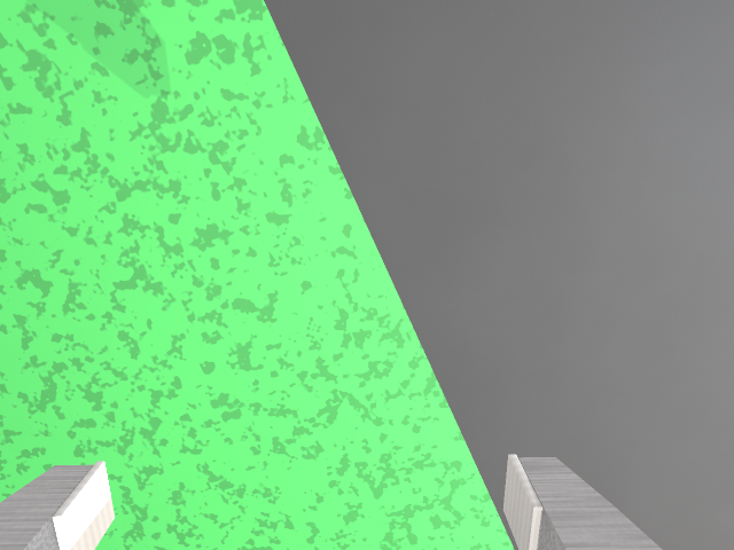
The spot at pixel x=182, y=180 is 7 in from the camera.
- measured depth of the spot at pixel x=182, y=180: 7 in
